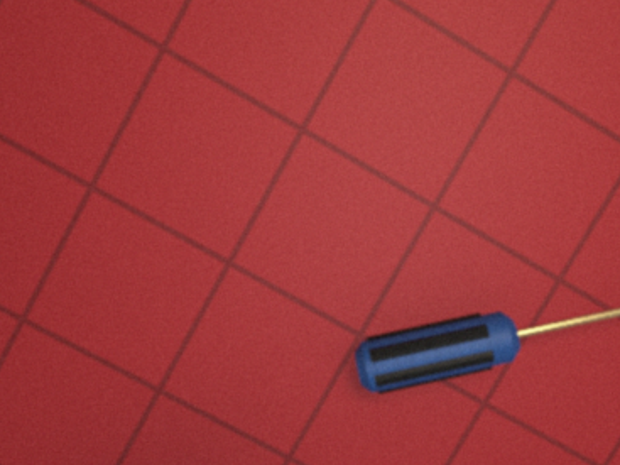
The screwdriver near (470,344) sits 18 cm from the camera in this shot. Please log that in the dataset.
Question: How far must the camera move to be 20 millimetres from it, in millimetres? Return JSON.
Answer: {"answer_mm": 160}

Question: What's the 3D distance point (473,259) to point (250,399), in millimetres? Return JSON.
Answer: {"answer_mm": 94}

